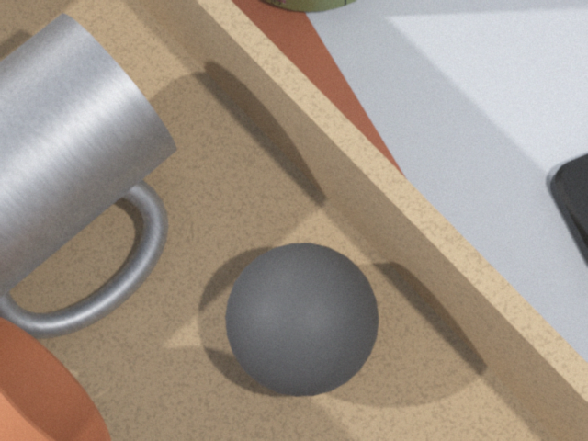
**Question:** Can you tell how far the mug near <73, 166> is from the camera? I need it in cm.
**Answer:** 33.7 centimetres or so.

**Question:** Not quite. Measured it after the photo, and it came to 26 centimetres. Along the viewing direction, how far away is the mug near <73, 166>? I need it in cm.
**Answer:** The stated value is 26 centimetres.

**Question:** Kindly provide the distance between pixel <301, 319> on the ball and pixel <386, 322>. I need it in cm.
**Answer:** Straight line: 5.1 centimetres.

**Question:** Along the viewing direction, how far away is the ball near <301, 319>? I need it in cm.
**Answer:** 25.9 centimetres from the camera.

